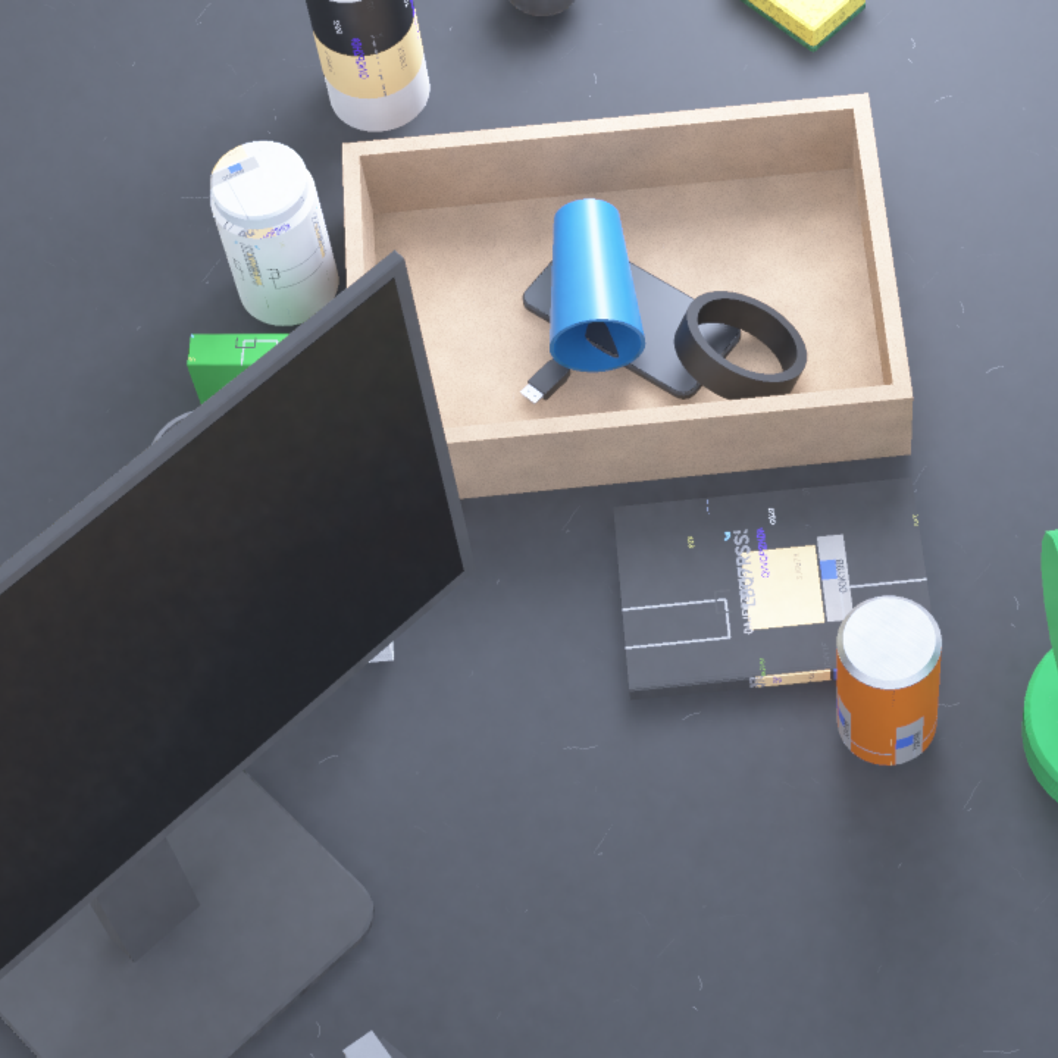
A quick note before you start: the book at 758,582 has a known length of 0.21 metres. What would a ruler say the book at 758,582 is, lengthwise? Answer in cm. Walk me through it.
Real span = 21.0 cm (as stated)
There's nothing to calculate: the length is 21.0 cm.
